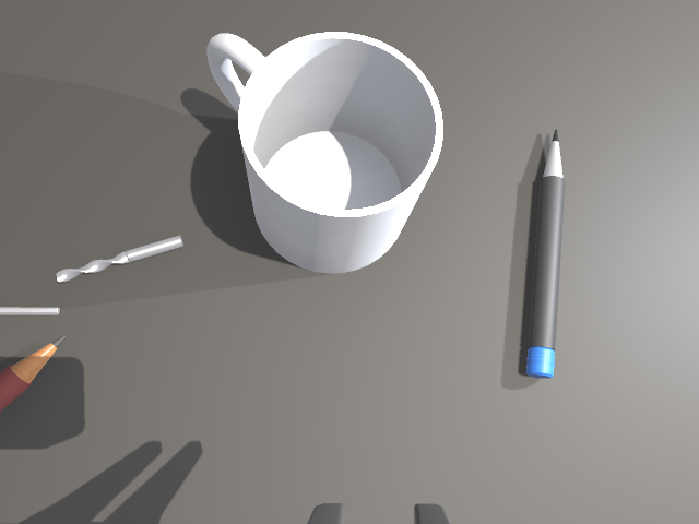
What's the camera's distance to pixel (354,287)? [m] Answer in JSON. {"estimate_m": 0.307}
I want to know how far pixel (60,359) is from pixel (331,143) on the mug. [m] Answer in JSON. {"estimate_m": 0.163}
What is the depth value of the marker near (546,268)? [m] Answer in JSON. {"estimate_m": 0.305}
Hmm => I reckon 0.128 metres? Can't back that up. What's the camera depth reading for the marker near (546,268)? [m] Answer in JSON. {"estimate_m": 0.305}
